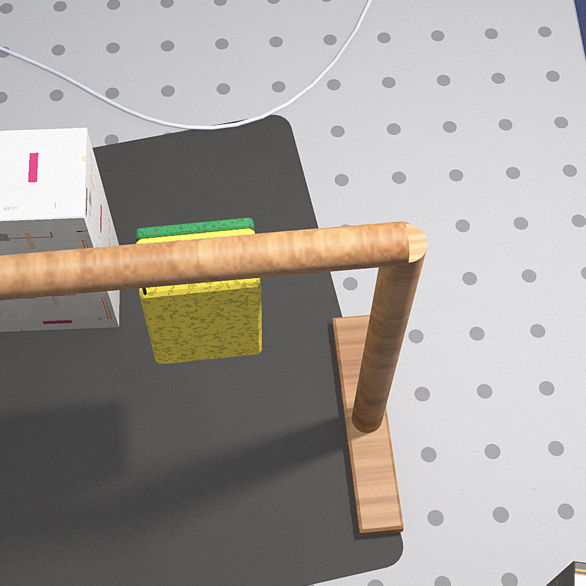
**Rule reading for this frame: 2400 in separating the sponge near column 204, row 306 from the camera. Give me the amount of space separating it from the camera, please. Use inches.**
Roughly 23.7 in. The 2400 in figure must have the wrong number or unit.

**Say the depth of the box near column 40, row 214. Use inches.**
That's 27.2 in.

